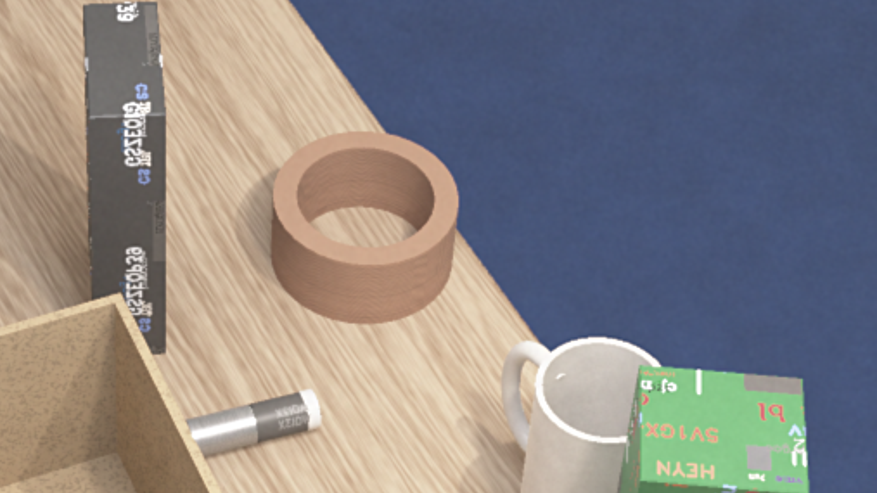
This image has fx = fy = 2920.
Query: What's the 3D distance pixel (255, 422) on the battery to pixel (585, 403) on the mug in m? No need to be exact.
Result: 0.2 meters.
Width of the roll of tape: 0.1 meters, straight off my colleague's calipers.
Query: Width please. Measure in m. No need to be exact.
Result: 0.1 meters.
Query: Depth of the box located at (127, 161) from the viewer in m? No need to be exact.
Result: 1.5 meters.
